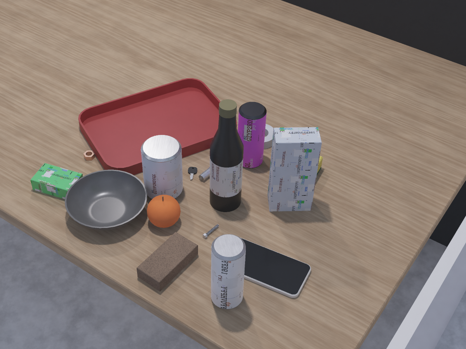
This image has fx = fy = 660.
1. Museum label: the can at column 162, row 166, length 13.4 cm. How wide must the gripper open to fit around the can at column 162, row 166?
Roughly 8.7 cm.
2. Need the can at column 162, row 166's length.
13.4 cm.
